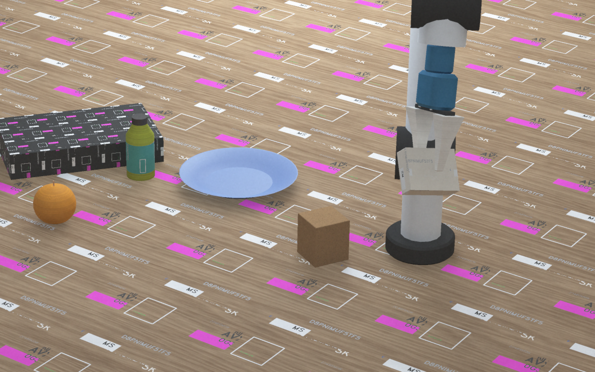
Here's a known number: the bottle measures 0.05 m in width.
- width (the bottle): 0.05 m
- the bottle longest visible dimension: 0.12 m
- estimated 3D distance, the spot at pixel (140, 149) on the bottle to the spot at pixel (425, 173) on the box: 0.8 m
